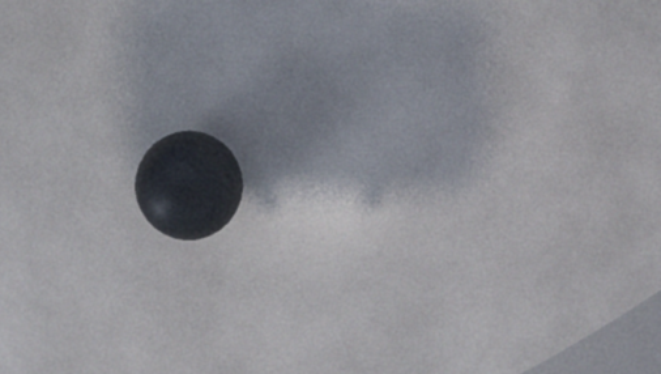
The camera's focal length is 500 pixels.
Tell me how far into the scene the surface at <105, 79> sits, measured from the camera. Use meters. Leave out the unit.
0.184

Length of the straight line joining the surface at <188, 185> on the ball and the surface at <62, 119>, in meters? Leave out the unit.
0.08

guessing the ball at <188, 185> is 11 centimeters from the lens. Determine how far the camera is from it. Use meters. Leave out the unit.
0.156

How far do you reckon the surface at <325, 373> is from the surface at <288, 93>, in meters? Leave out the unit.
0.126

